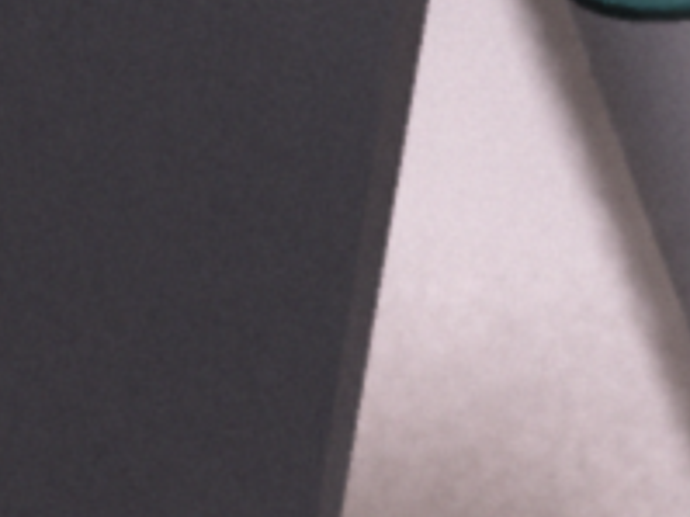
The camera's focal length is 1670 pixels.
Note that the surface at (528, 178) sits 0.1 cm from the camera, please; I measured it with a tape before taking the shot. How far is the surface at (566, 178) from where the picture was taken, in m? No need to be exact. 0.1m
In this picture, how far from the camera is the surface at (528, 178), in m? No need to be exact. It looks closer to 0.1m, so I'd double-check that 0.1 cm.
